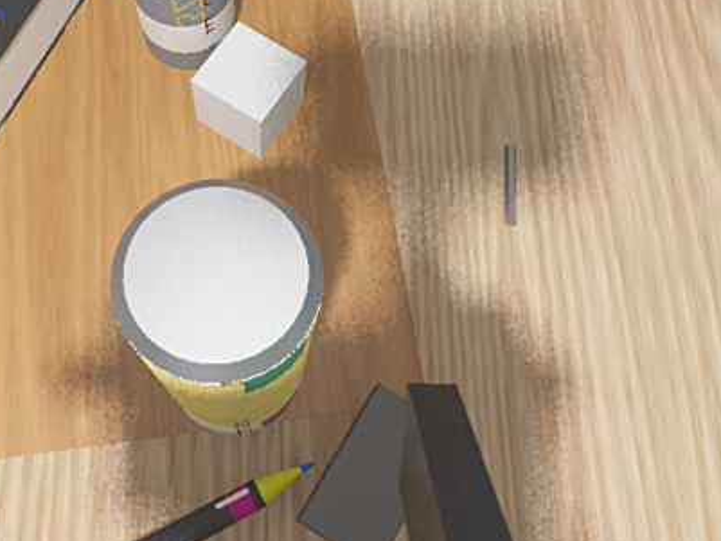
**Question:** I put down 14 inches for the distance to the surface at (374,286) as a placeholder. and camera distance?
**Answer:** 13.1 inches

